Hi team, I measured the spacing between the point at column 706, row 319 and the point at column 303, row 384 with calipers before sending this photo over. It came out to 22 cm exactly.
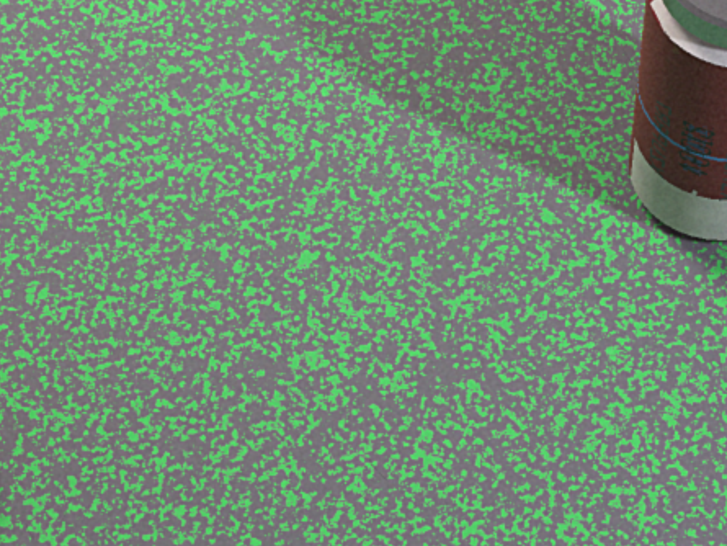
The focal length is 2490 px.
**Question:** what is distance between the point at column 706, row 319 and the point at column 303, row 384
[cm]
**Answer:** 22

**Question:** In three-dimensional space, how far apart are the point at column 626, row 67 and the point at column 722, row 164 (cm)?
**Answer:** 15.2

